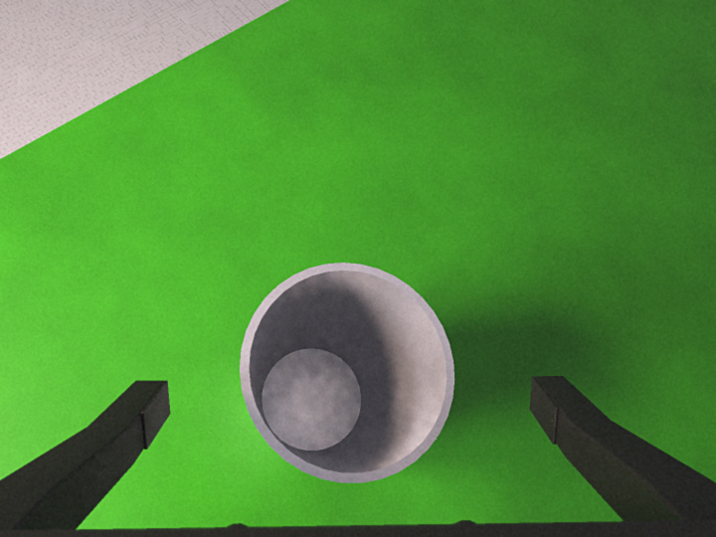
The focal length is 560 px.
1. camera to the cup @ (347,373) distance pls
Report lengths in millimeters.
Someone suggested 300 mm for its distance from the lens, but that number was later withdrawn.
about 271mm
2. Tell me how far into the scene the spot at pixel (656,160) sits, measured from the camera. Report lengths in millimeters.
about 380mm
